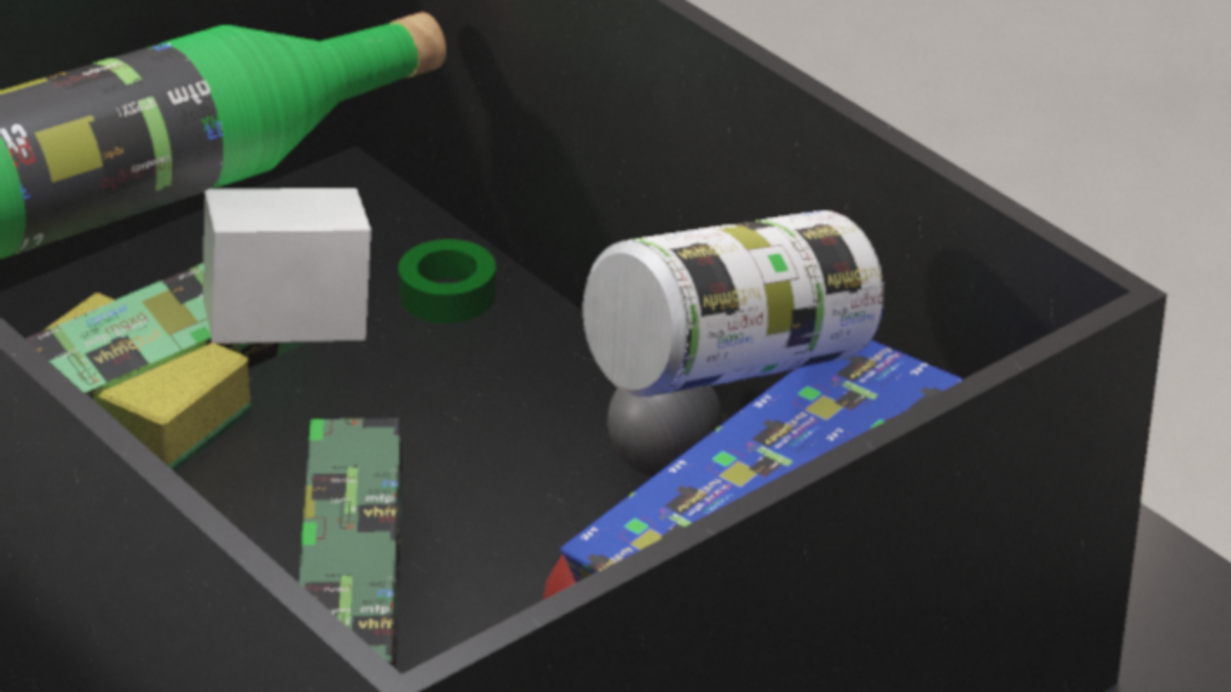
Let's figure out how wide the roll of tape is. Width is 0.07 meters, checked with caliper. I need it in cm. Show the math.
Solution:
True span = 7.0 cm, as given
So the width is 7.0 cm.
